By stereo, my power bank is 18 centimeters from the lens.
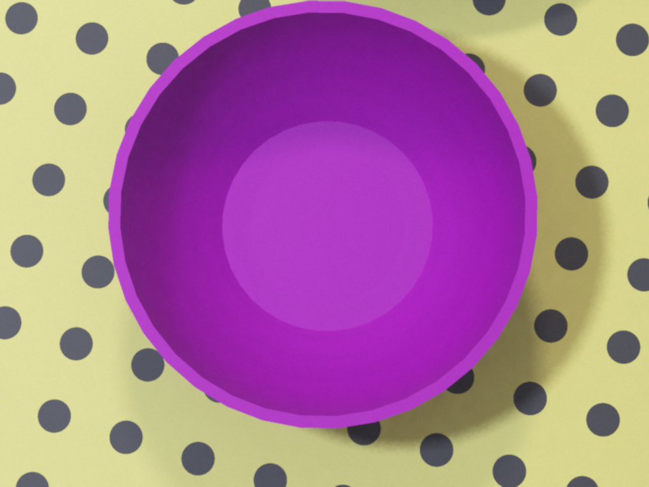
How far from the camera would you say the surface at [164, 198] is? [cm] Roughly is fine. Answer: Around 53 centimeters.
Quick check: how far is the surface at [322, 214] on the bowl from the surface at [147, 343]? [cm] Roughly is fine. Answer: Around 6 centimeters.
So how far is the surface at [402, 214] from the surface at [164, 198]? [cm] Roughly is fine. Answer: Around 6 centimeters.
